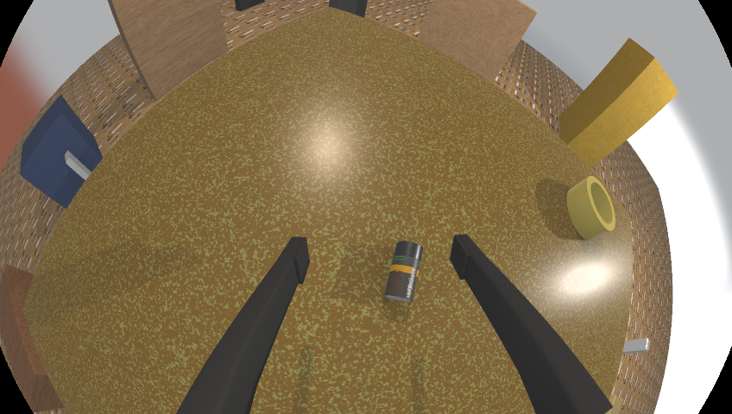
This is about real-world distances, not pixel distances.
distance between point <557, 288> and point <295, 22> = 650 millimetres
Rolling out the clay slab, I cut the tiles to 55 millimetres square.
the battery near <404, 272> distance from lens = 198 millimetres
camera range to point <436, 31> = 1185 millimetres
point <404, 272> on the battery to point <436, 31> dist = 1557 millimetres
